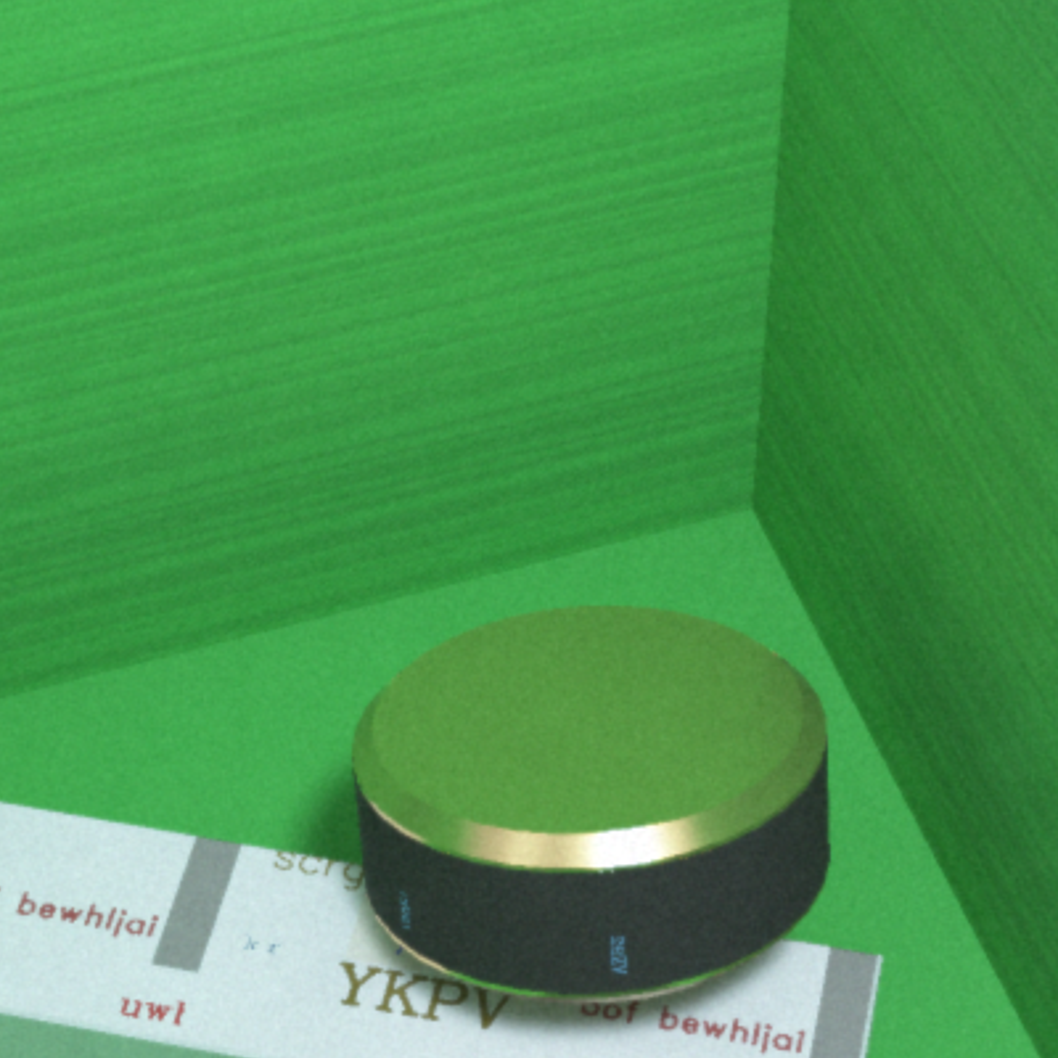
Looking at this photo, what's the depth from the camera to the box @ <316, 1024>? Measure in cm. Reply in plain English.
I'd say 59.2 cm.
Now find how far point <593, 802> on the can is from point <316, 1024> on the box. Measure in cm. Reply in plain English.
About 6.8 cm.
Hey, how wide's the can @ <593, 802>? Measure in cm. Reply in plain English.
Around 8.1 cm, I'd say.
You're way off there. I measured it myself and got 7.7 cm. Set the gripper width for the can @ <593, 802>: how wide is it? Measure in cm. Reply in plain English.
According to the information above, 7.7 cm.
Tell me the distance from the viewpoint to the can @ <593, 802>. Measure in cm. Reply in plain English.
The camera is 54 cm from the can @ <593, 802>.
